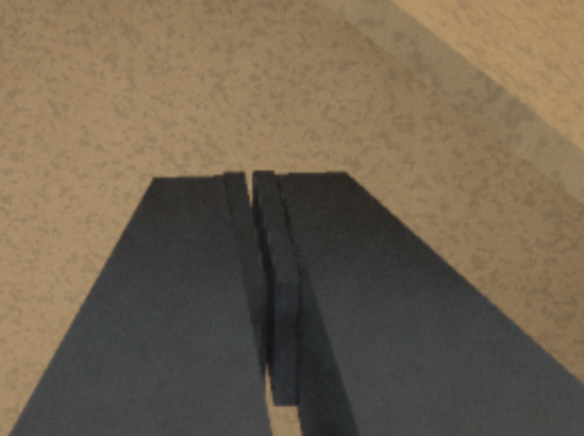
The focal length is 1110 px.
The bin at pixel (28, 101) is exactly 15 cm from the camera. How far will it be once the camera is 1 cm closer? 14 cm.
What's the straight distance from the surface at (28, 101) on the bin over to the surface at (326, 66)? 4.1 cm.
